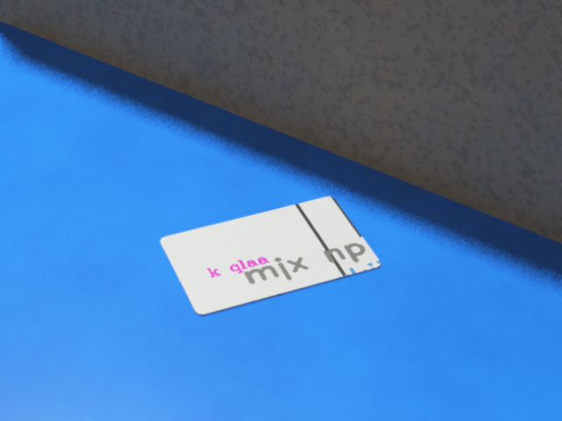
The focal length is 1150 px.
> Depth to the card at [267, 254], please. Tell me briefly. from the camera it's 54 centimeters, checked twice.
The depth is 54 centimeters.
